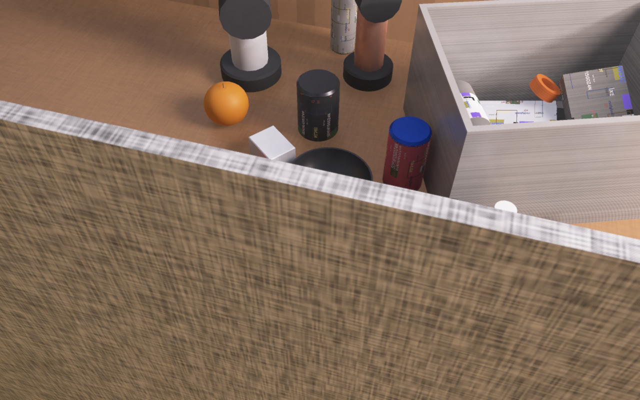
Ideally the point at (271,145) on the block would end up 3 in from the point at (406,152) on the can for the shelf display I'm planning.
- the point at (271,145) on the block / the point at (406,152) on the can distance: 9 in
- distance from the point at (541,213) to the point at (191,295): 22 in
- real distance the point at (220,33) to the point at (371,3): 16 in
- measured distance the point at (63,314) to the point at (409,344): 18 in
